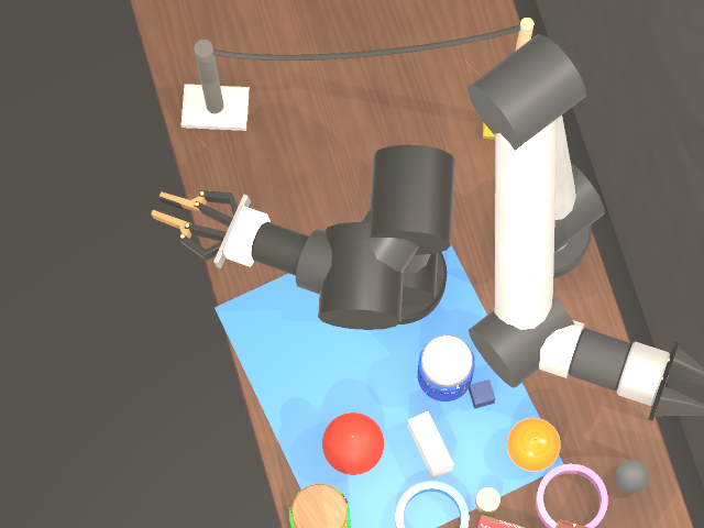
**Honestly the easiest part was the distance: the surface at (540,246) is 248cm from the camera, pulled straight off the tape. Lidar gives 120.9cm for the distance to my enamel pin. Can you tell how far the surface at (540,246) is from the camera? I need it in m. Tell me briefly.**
The depth is 2.48 m.

